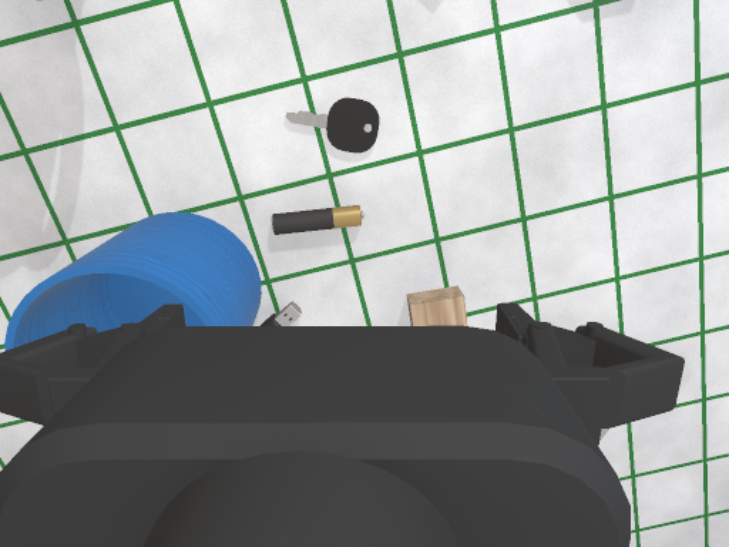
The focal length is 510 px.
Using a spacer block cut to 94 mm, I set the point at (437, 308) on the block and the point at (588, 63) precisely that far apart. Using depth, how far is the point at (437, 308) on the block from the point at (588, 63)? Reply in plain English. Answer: Straight-line distance, the point at (437, 308) on the block to the point at (588, 63): 94 mm.
